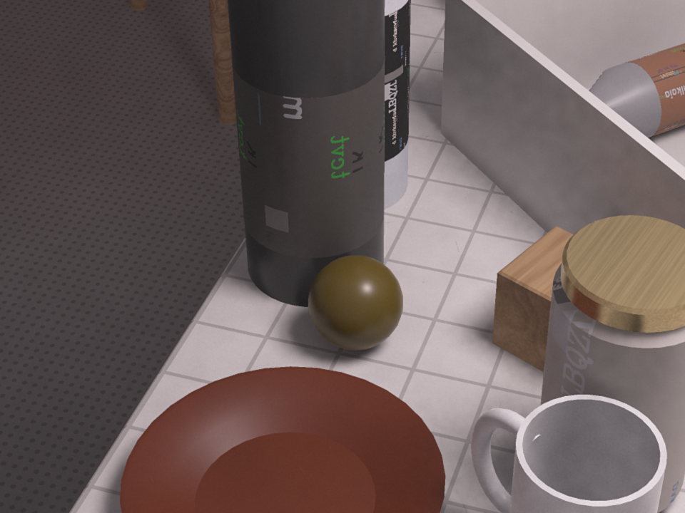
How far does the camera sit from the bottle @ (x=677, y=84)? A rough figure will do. 1.01 m
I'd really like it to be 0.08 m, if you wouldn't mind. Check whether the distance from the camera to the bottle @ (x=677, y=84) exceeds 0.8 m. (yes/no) yes
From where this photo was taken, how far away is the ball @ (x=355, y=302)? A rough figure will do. 0.82 m
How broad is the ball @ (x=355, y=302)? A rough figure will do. 0.06 m
